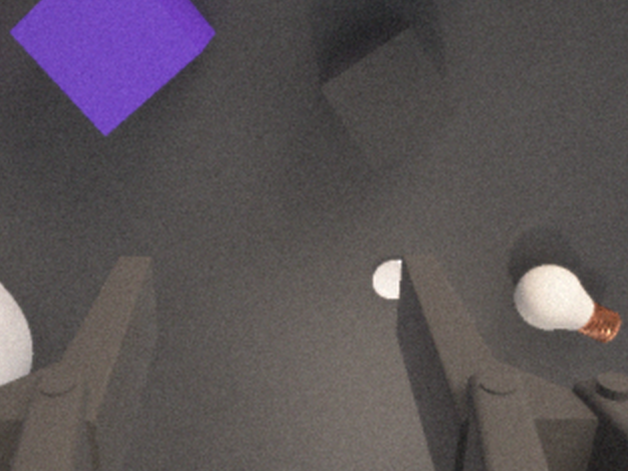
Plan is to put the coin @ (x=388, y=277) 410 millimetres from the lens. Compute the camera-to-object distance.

322 millimetres

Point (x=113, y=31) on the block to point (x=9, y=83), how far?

73 millimetres

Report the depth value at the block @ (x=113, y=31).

242 millimetres

